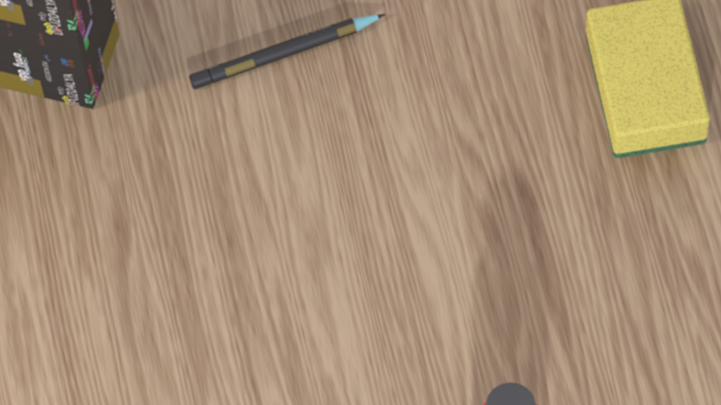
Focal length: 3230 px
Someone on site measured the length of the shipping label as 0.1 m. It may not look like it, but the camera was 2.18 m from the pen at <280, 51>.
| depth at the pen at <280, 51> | 2.18 m |
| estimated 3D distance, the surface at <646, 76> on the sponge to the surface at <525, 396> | 0.29 m |
